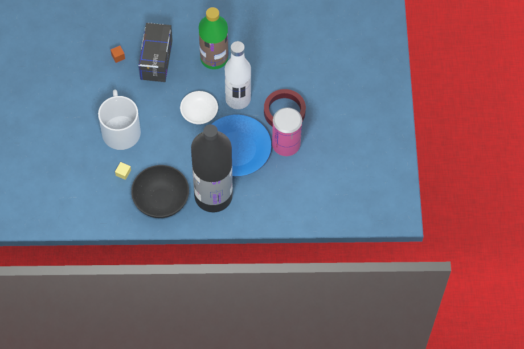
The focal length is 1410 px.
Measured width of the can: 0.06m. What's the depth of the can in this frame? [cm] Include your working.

Actual size = 6.0 cm, as given
Opposite edges: (272, 131), (300, 132)
Size in the image = sqrt((300 - 272)**2 + (132 - 131)**2) = 28 px
Depth = focal length * actual size / size in the image = 1410 * 6.0 / 28 = 302.1 cm
